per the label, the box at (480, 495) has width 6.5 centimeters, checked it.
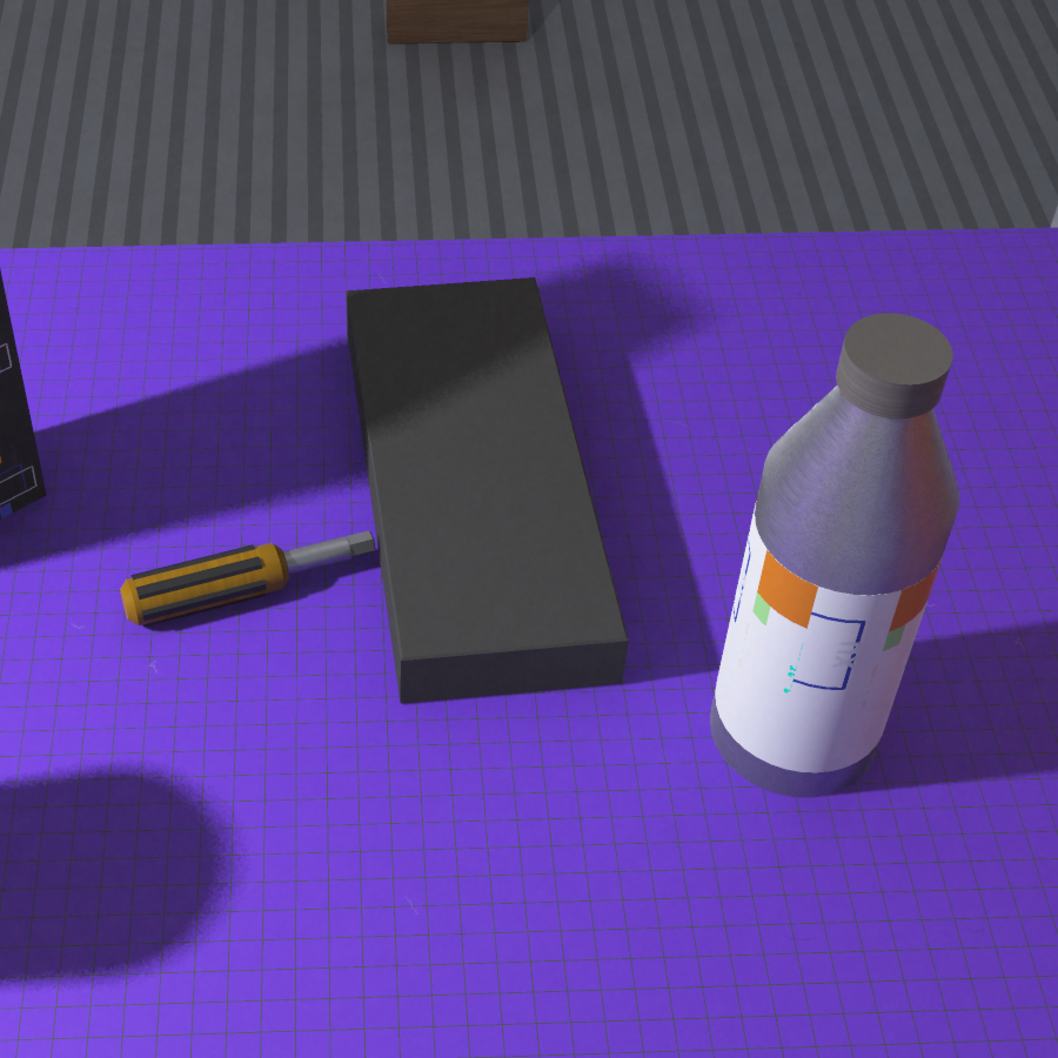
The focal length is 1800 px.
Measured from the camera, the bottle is 42.1 centimeters away.
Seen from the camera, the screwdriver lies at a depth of 52.4 centimeters.
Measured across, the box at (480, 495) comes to 6.5 centimeters.
